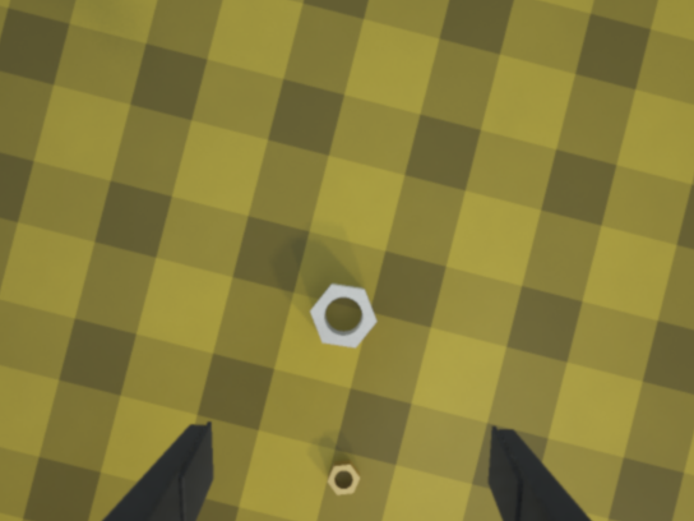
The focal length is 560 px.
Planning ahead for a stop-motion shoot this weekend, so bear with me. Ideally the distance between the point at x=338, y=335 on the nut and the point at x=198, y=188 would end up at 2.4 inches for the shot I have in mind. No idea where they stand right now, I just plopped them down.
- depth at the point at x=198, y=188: 7.7 inches.
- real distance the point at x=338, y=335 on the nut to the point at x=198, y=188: 2.8 inches.
